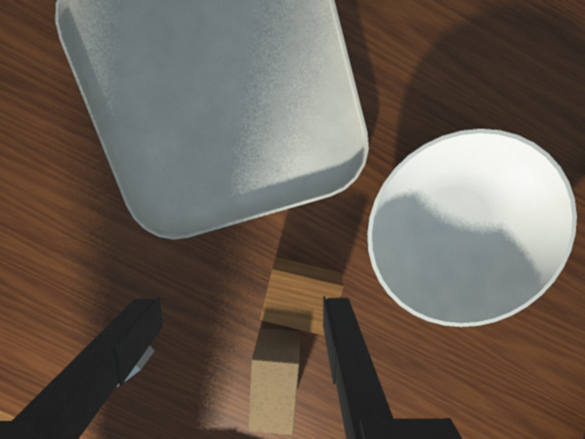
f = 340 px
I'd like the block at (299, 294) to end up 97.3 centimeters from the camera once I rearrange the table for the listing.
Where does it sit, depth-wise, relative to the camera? around 26.3 centimeters
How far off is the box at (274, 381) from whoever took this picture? around 26.1 centimeters
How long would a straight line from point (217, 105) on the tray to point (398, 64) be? around 14 centimeters
